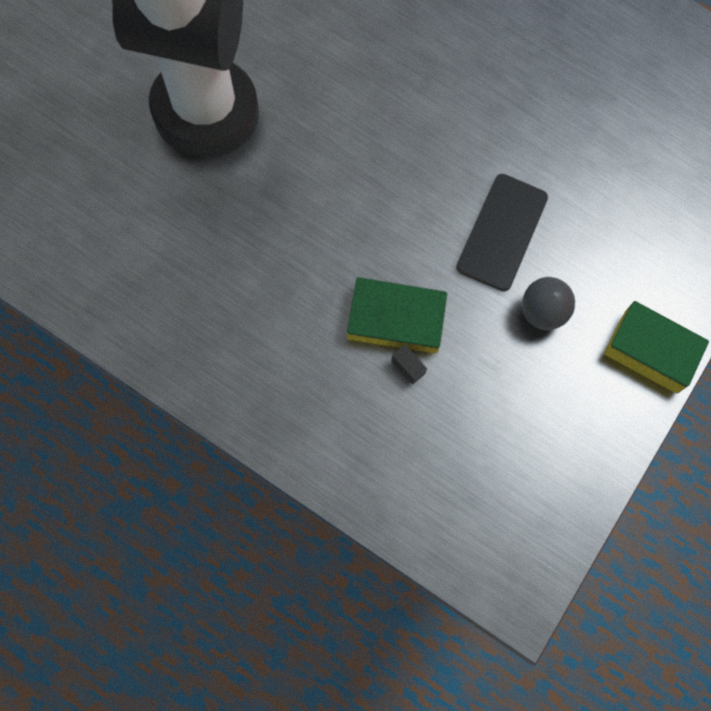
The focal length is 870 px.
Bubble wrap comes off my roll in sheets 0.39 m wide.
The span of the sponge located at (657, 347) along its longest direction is 0.11 m.
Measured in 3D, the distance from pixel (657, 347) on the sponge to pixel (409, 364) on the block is 0.31 m.
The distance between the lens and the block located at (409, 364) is 1.04 m.
